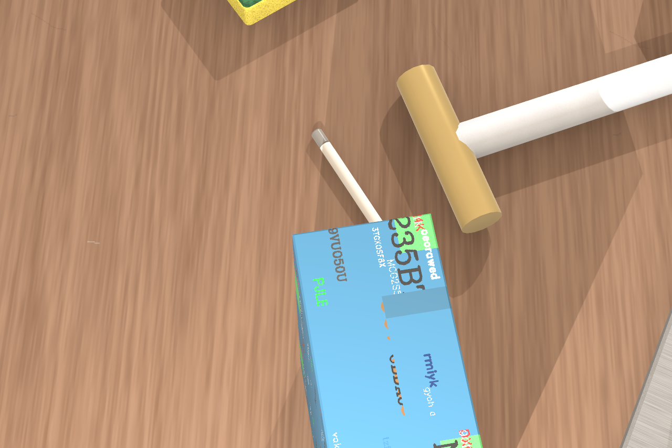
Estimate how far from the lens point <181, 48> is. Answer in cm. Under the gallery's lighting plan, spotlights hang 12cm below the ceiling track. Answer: 71.5 cm
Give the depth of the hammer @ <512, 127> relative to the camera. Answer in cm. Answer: 66.7 cm
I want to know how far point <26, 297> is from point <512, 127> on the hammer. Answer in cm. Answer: 31.8 cm
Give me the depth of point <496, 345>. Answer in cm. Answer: 63.7 cm
